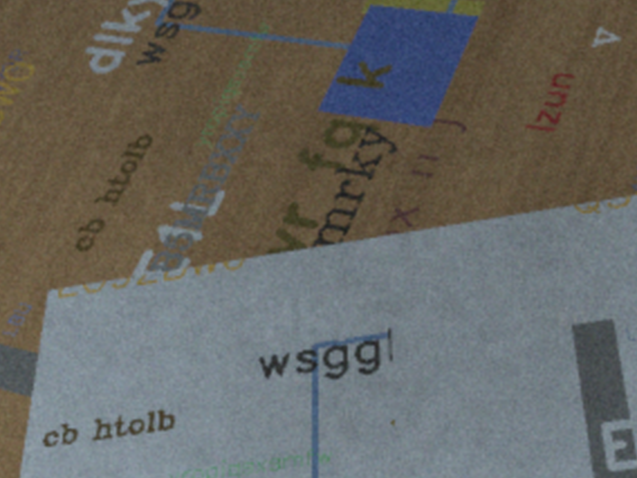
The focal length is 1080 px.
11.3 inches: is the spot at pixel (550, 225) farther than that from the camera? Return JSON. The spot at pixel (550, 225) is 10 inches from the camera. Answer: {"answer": false}
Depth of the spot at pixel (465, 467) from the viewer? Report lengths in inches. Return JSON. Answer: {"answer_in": 8.8}
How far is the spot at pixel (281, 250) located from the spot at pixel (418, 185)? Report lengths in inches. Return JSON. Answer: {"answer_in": 1.5}
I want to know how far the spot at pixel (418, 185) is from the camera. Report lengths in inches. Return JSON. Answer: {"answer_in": 10.7}
